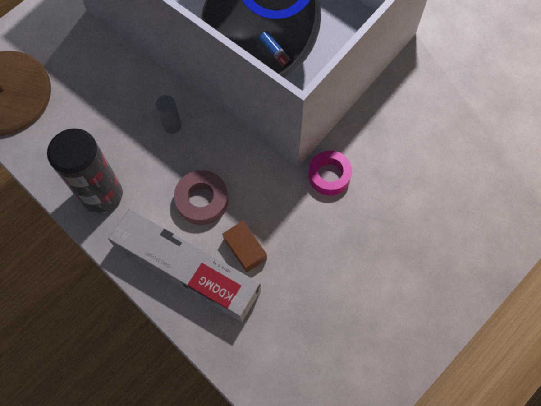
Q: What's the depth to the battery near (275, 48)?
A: 82.8 centimetres.
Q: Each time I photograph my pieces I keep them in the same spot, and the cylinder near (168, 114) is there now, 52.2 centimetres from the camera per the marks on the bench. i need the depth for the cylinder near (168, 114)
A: 52.2 centimetres.
